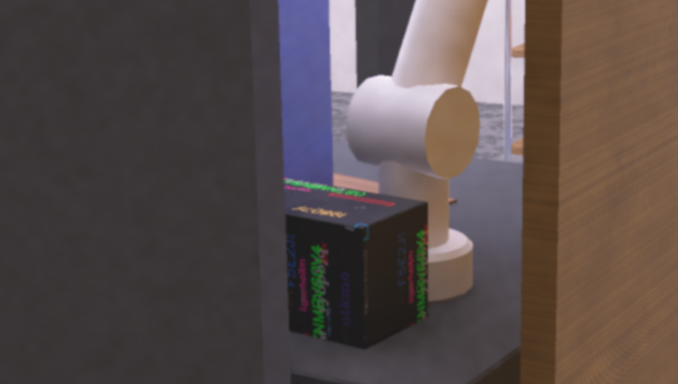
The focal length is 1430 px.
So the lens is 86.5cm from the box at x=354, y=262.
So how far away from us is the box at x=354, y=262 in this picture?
It's 86.5cm.
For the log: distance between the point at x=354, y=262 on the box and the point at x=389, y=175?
It comes to 10.5cm.
